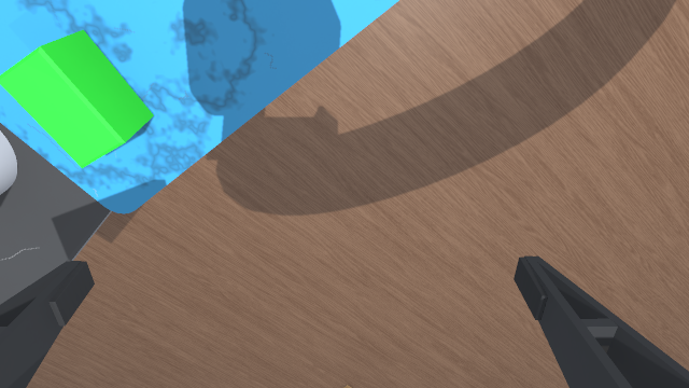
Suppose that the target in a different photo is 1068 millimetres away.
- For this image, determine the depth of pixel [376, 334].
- 1227 millimetres.
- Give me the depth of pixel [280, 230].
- 1046 millimetres.
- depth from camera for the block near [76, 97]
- 153 millimetres.
